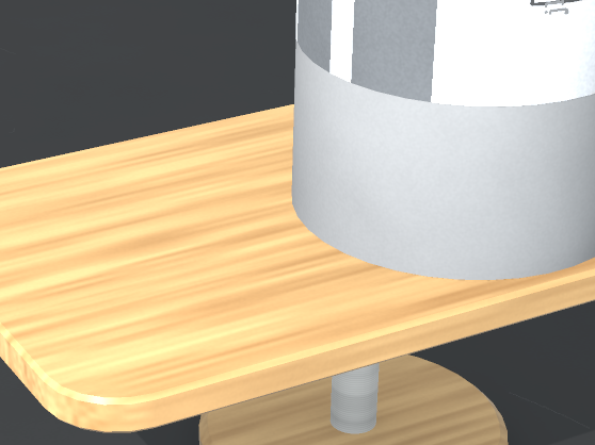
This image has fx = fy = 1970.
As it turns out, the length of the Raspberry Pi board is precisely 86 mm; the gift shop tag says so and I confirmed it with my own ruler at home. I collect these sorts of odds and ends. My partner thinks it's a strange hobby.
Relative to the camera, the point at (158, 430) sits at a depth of 488 mm.
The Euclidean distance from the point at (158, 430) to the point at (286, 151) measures 77 mm.
